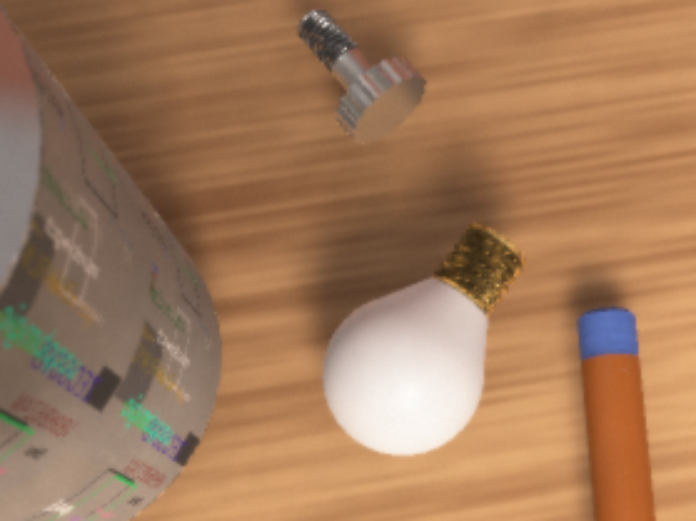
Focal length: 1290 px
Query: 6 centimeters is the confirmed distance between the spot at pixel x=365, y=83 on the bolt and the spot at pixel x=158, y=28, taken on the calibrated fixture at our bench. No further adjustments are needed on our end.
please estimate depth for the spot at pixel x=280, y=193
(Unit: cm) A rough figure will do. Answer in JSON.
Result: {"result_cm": 30}
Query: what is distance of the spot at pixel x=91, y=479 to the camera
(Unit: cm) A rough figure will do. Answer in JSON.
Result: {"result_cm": 24}
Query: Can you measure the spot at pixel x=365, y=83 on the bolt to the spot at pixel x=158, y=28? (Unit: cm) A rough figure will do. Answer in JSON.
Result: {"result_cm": 6}
